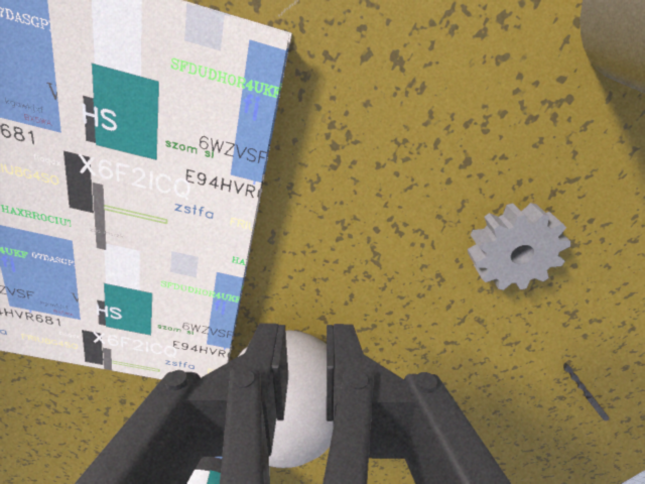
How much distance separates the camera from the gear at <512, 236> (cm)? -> 14.9 centimeters
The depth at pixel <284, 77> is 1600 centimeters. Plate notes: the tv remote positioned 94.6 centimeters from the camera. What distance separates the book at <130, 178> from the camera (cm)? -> 14 centimeters
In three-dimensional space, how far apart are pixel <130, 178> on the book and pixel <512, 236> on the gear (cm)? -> 15.1 centimeters
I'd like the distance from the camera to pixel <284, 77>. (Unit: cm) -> I think there's been a mix-up: it looks like 13 centimeters, not 1600 centimeters.
